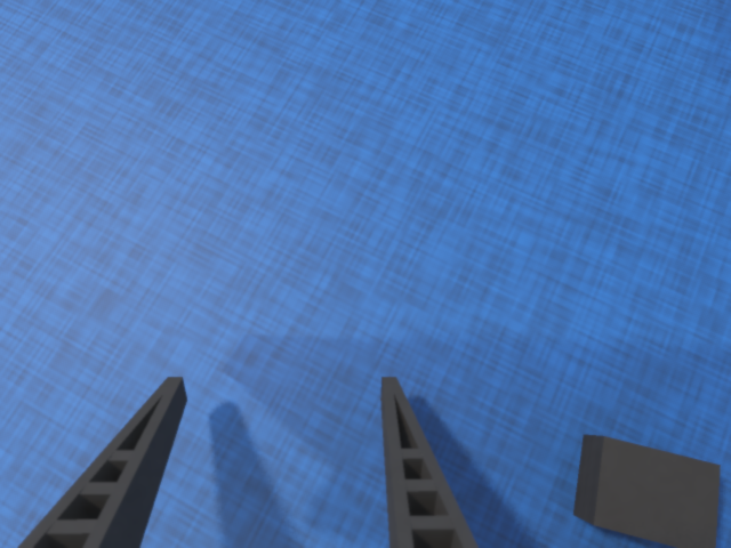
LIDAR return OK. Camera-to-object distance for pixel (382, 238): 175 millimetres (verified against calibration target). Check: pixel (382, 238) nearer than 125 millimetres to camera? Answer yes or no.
no
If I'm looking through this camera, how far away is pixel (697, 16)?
197 millimetres
